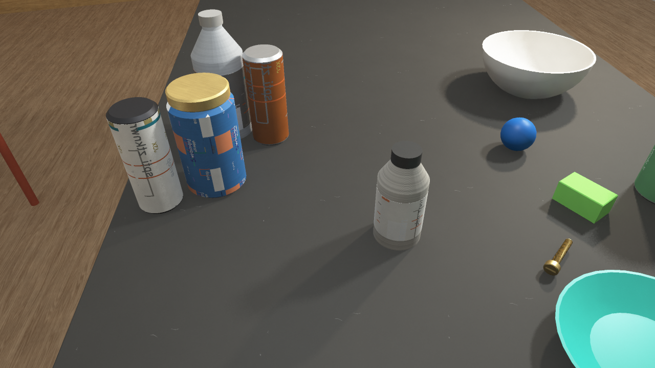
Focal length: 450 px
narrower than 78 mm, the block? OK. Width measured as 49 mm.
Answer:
yes
